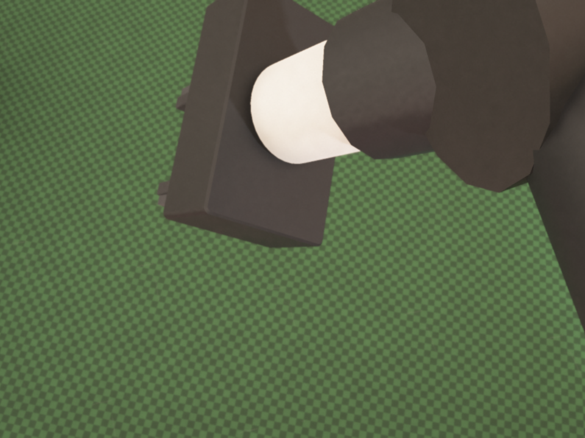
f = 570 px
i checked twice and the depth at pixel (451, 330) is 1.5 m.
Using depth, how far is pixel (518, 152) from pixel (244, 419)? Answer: roughly 1.372 m
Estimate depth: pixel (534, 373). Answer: roughly 1.453 m
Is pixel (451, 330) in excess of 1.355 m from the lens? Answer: yep
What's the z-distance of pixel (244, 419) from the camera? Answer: roughly 1.401 m
